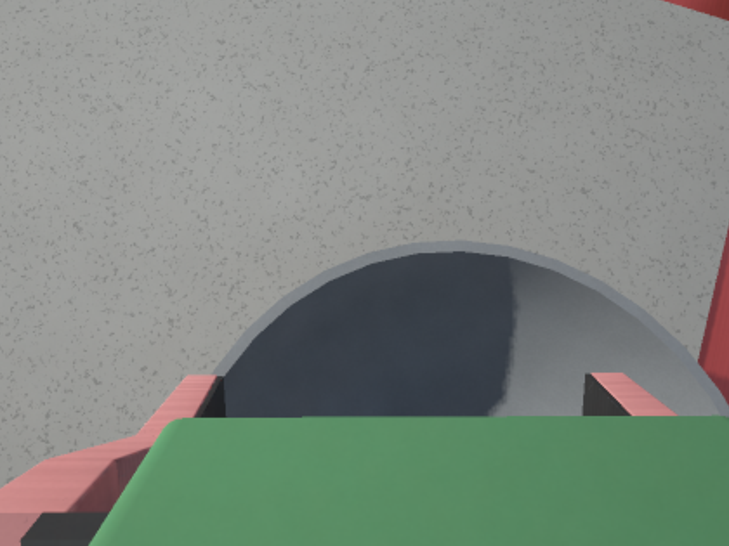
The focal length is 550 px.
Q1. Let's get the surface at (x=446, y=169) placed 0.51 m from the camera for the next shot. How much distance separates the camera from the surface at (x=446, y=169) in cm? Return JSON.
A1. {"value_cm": 19.9}

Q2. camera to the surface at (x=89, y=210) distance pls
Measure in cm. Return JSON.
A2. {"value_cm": 19.1}

